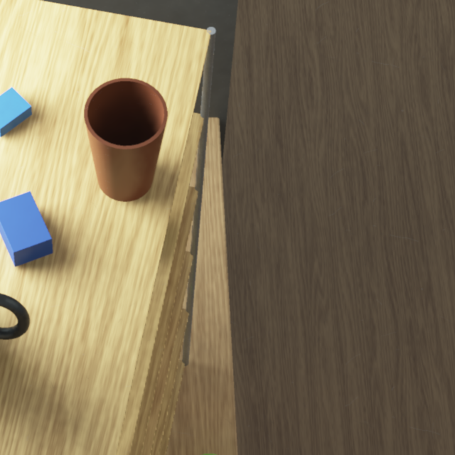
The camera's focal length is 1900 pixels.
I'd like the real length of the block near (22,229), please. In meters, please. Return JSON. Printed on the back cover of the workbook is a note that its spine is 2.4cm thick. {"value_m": 0.06}
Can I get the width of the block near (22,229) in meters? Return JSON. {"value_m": 0.04}
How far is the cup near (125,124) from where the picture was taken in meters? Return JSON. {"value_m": 1.6}
